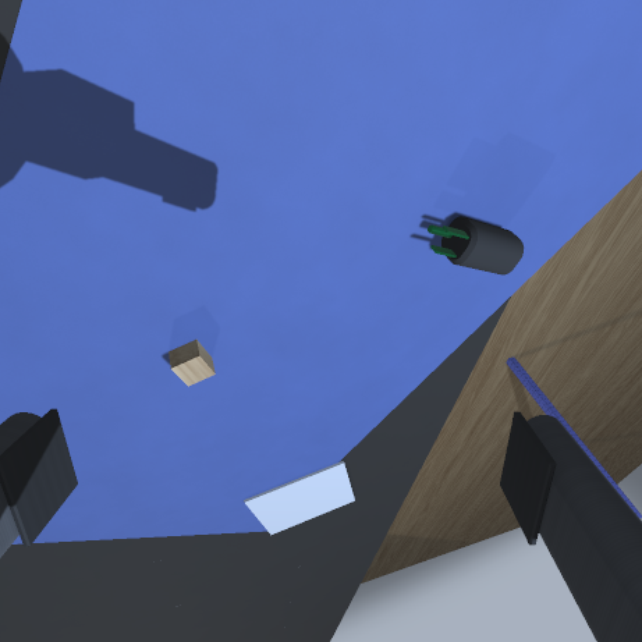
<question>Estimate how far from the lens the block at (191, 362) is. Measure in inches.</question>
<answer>10.2 inches</answer>
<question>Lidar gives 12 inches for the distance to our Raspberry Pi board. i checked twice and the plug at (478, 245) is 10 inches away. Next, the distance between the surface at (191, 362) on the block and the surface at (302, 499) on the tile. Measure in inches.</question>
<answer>10.5 inches</answer>
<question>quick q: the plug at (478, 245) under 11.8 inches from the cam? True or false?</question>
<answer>true</answer>
